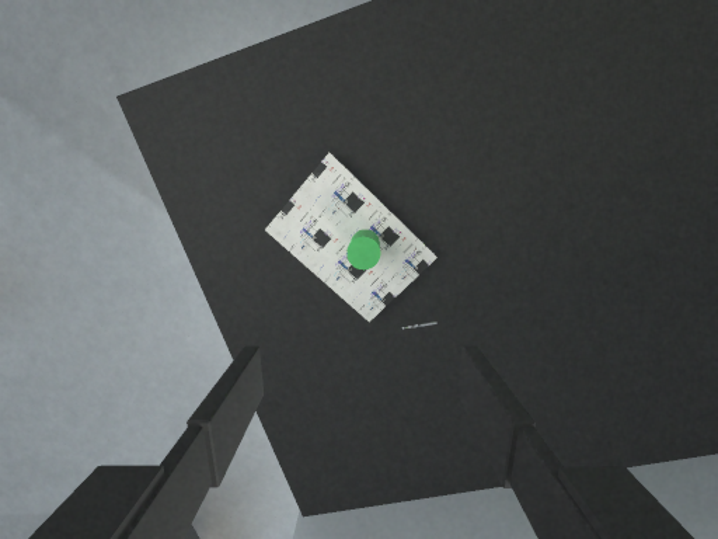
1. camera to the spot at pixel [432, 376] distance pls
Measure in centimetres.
About 49.6 cm.
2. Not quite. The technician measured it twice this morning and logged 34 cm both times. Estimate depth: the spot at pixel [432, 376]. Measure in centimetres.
34 cm.
